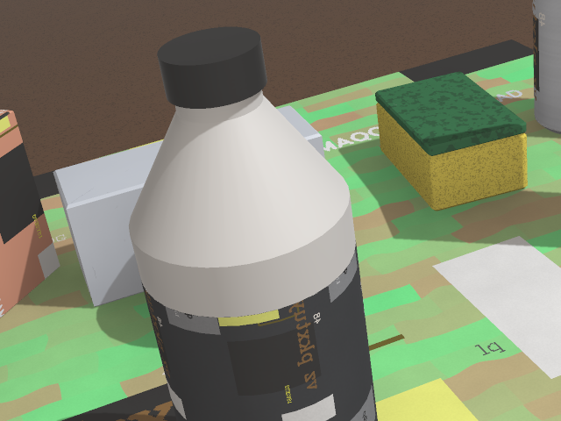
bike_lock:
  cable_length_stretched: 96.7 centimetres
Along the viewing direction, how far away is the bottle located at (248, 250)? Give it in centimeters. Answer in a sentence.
In camera coordinates, the bottle located at (248, 250) has a depth of 27.4 centimetres.
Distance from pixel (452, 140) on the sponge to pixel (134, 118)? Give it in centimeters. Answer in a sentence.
Measured in 3D, the distance from pixel (452, 140) on the sponge to pixel (134, 118) is 216.7 centimetres.
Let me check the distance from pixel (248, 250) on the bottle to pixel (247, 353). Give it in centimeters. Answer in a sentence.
Going straight from pixel (248, 250) on the bottle to pixel (247, 353) covers 3.4 centimetres.
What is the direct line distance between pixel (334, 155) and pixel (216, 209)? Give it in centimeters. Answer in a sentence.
The straight-line distance between pixel (334, 155) and pixel (216, 209) is 32.8 centimetres.
